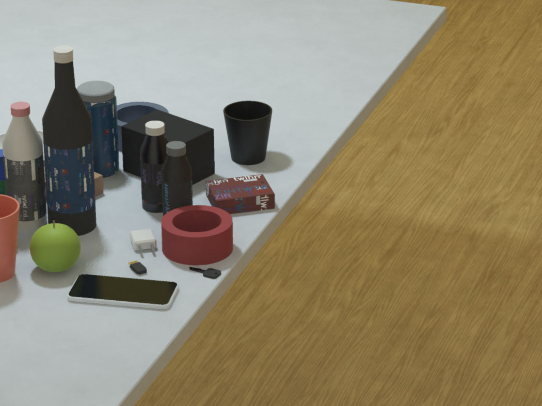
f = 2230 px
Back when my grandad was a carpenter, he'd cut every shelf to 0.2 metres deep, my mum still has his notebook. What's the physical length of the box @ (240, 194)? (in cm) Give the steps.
Distance: about 355.2 cm
Endpoints: (208, 198), (272, 190)
Size in the image = sqrt((272 - 208)^2 + (198 - 190)^2) = 64 px
Actual size = distance * size in the image / focal length = 355.2 * 64 / 2230 = 10.2 cm
